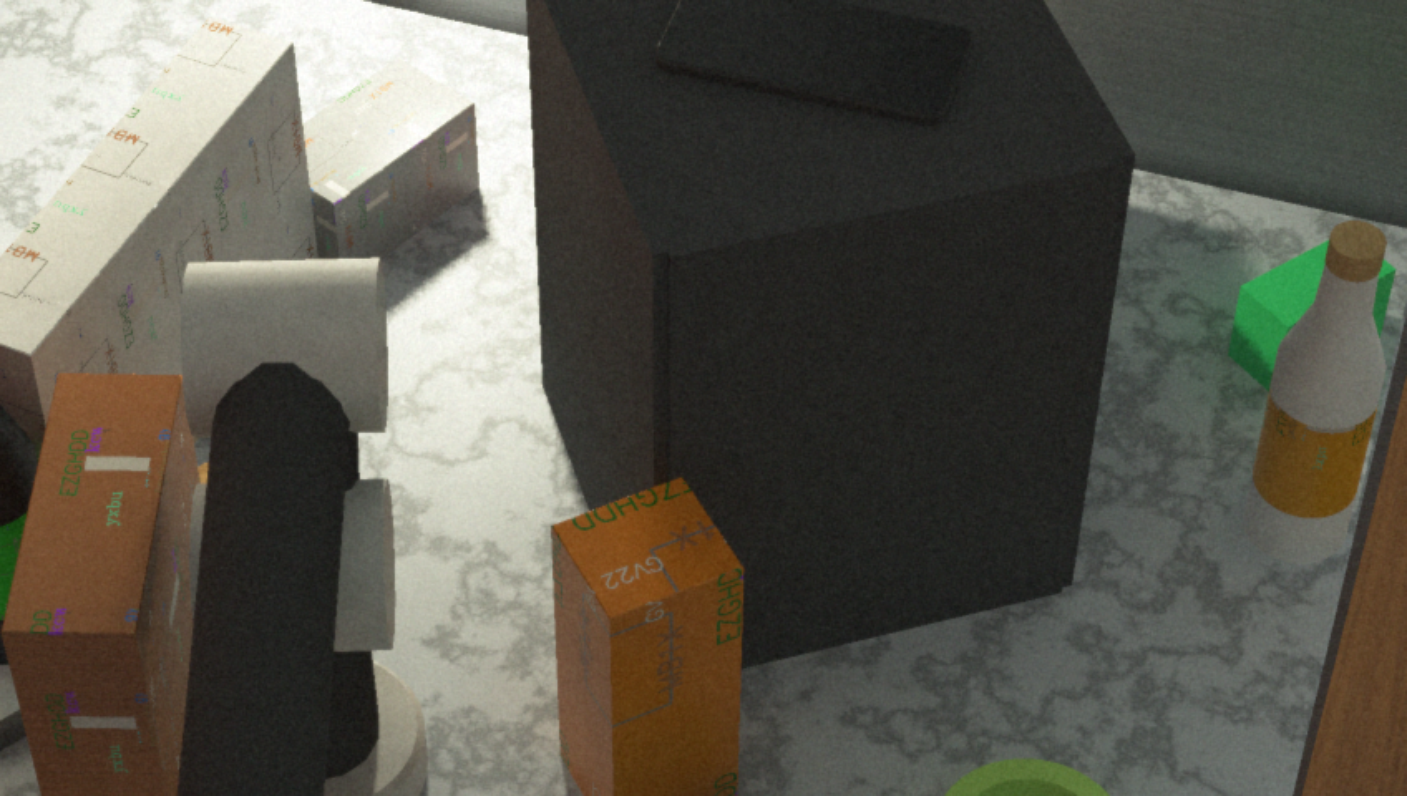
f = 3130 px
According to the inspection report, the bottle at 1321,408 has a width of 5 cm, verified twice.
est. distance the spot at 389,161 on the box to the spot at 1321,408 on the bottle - 50 cm
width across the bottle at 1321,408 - 5 cm
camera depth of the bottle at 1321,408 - 145 cm
